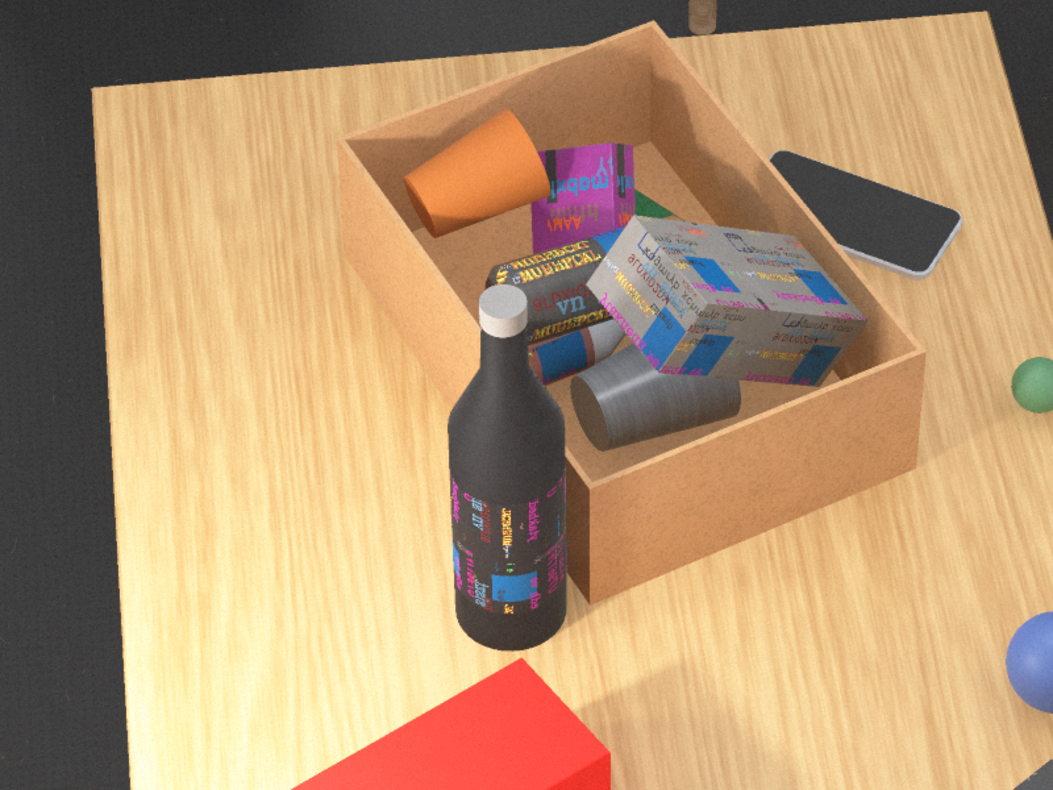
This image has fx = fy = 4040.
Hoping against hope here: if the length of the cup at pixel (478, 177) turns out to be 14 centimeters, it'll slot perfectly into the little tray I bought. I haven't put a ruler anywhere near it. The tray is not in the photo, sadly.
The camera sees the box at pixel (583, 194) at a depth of 289 centimeters.
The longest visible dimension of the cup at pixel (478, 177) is 10 centimeters.
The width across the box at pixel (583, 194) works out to 7 centimeters.
